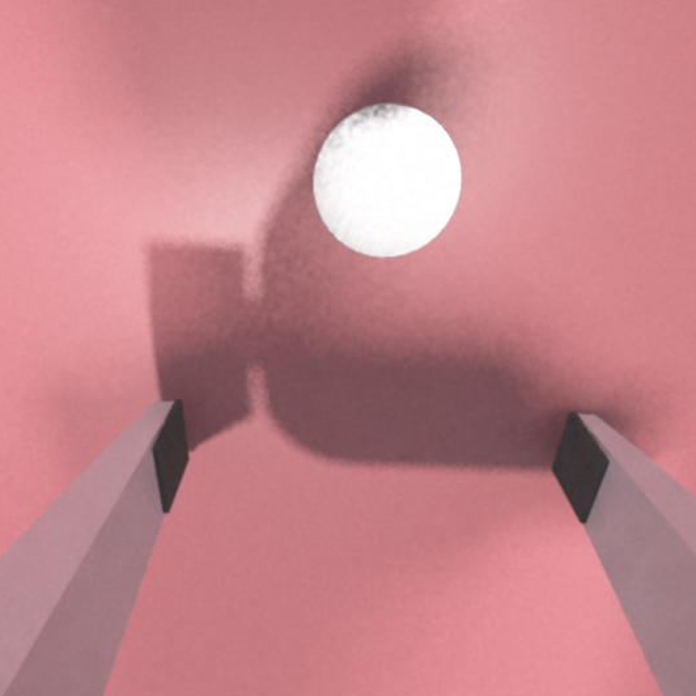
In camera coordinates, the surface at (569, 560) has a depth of 0.118 m.
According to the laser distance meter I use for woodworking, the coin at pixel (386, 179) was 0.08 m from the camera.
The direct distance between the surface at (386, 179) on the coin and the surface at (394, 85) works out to 0.013 m.
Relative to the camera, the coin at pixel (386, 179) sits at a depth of 0.08 m.
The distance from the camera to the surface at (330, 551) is 0.12 m.
